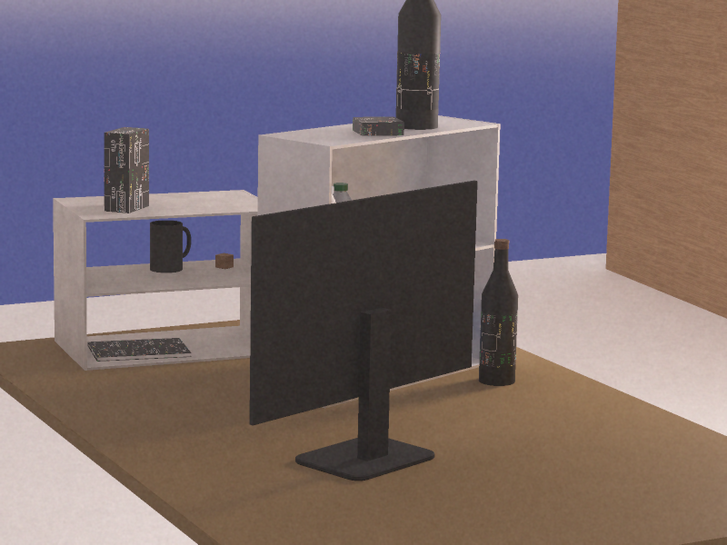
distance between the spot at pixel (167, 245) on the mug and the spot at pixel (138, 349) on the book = 0.24 meters
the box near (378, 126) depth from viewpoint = 4.04 meters
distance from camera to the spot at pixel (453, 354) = 3.79 meters
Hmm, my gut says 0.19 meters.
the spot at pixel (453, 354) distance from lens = 3.79 meters
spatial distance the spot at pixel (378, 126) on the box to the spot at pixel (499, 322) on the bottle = 0.48 meters
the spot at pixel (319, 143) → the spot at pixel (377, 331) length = 0.51 meters
